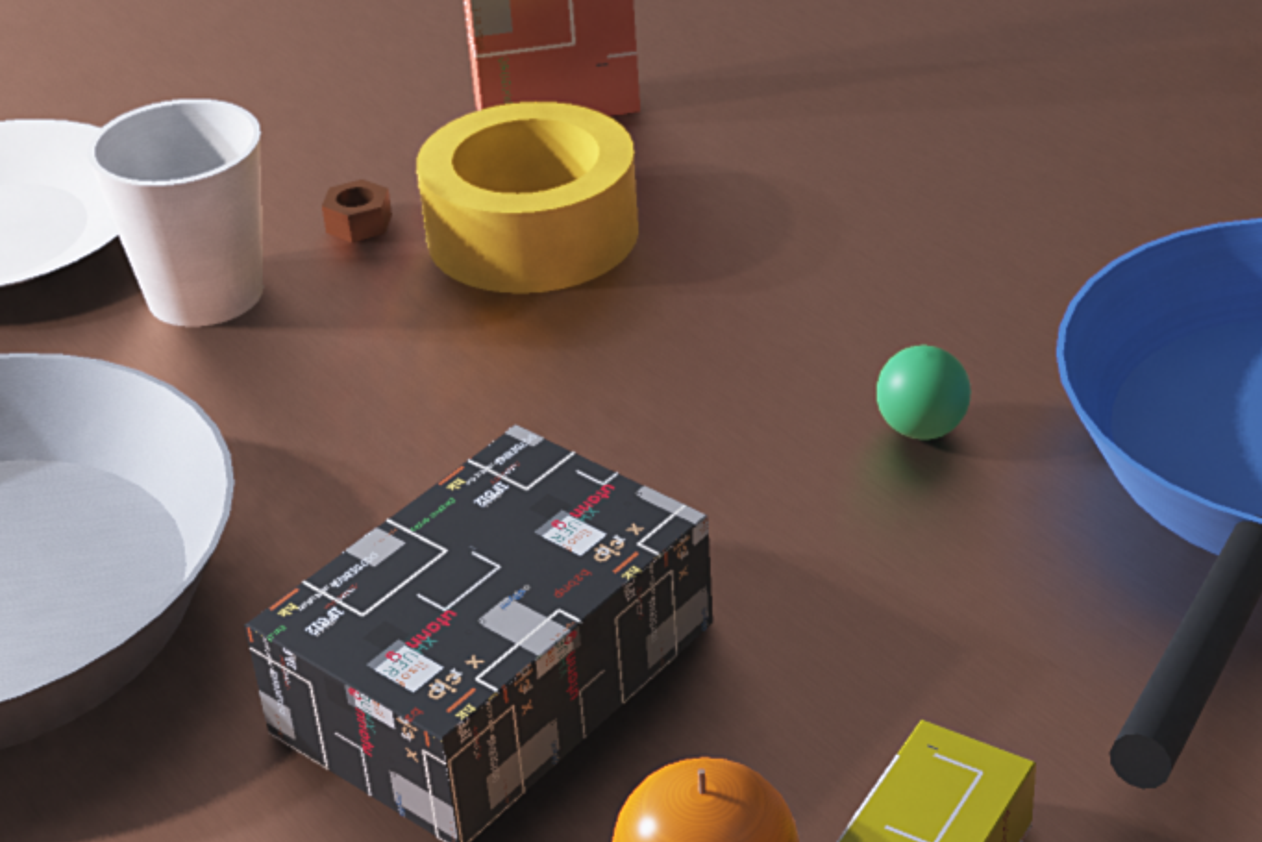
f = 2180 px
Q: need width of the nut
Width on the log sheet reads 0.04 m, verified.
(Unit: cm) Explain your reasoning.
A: Actual span = 4.0 cm (from the question)
No estimate is needed, so the answer is 4.0 cm.
